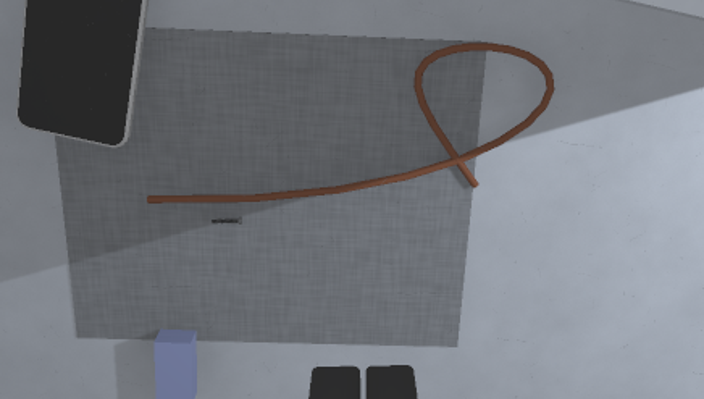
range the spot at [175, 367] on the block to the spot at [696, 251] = 38 centimeters
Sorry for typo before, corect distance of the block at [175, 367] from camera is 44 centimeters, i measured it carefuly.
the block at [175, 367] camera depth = 44 centimeters
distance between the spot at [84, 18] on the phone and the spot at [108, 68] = 3 centimeters
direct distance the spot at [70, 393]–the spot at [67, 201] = 15 centimeters
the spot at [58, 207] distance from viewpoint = 42 centimeters
